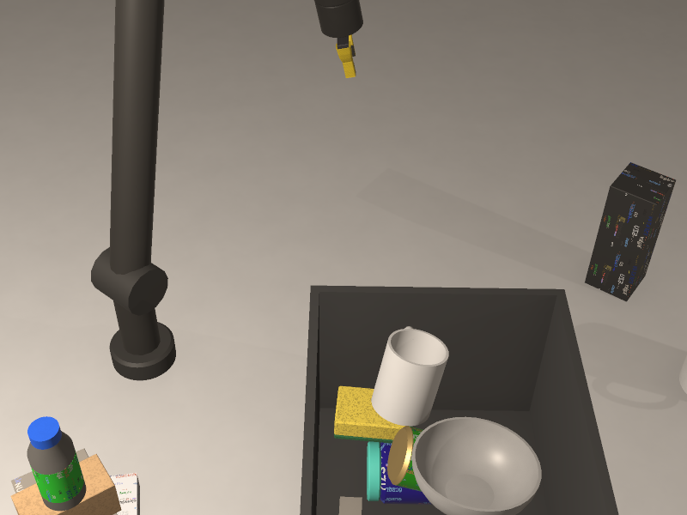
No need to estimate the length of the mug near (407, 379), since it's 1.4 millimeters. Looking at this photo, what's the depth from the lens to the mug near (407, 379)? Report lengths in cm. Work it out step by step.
1.4 millimeters can't be right, so I'll go by the picture.
Physical size: about 10.8 cm
Edge pixels: (394, 423), (423, 331)
Size in the image = sqrt((423 - 394)^2 + (423 - 331)^2) = 96 px
Focal length: about 930 px
Distance from the camera = focal length * physical size / size in the image = 930 * 10.8 / 96 = 104.6 cm
